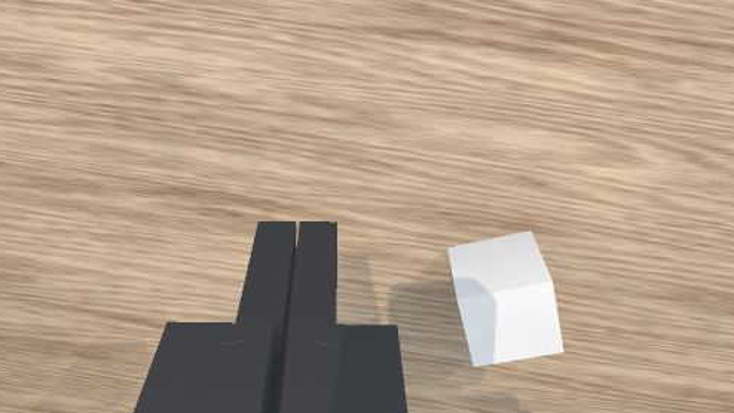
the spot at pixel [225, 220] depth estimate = 239 mm
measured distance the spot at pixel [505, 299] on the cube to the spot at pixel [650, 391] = 111 mm
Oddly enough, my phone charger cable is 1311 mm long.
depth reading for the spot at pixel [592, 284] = 252 mm
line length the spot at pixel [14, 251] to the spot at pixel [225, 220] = 92 mm
